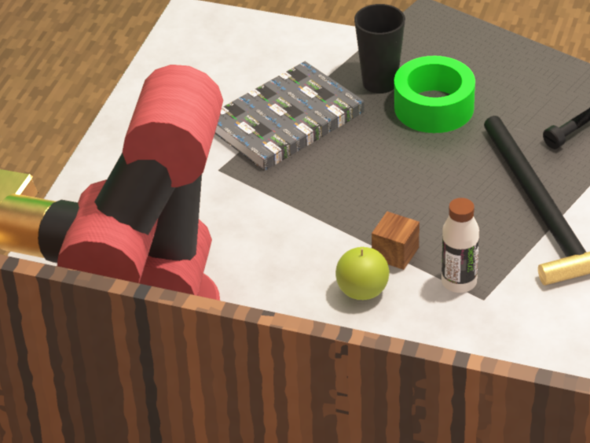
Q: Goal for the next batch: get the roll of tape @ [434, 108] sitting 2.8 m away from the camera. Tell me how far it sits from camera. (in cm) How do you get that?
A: True size: about 10.8 cm
Endpoints: (394, 94), (474, 94)
Apparent size = 474 - 394 = 80 px
Focal length: about 1820 px
Depth = focal length * true size / apparent size = 1820 * 10.8 / 80 = 245.7 cm
